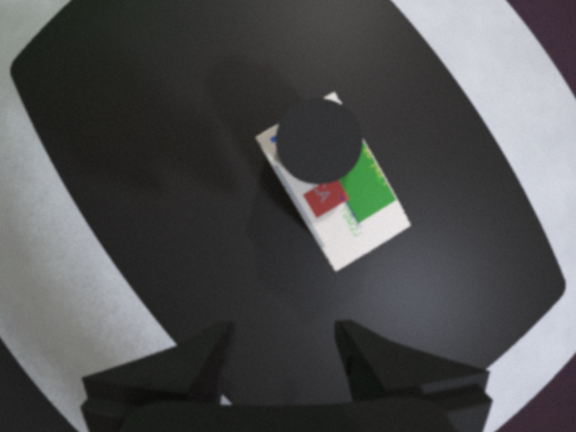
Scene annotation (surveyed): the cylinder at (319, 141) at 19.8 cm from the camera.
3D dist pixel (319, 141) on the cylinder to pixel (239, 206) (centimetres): 16.9
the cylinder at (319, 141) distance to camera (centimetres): 19.8
